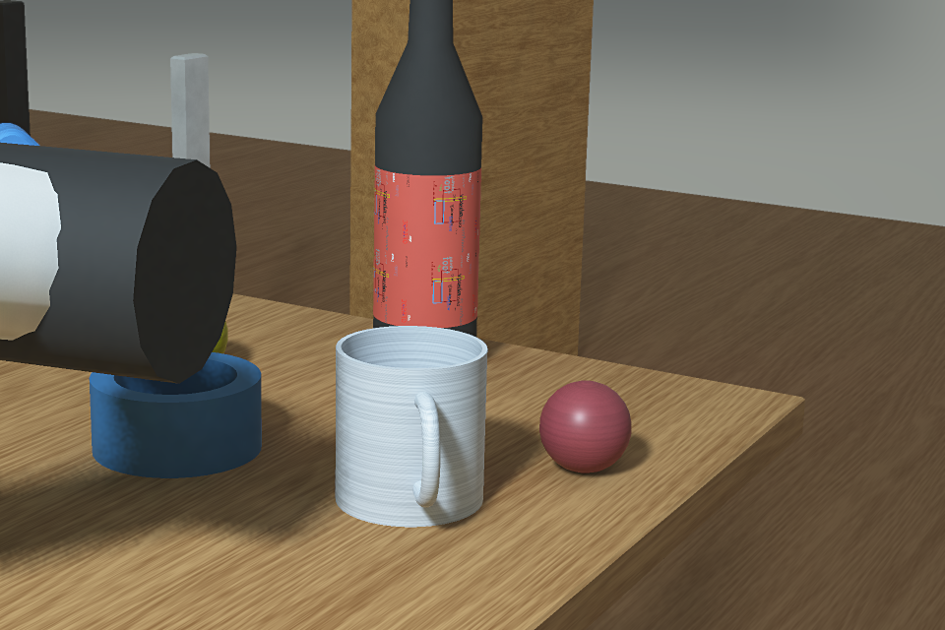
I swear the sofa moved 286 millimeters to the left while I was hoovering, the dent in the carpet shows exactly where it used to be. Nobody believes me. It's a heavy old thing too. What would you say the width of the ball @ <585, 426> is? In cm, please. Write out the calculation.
Depth: about 101.9 cm
Endpoints: (552, 459), (617, 394)
Apparent size = sqrt((617 - 552)^2 + (459 - 394)^2) = 92 px
Focal length: about 1680 px
Physical size = depth * apparent size / focal length = 101.9 * 92 / 1680 = 5.6 cm
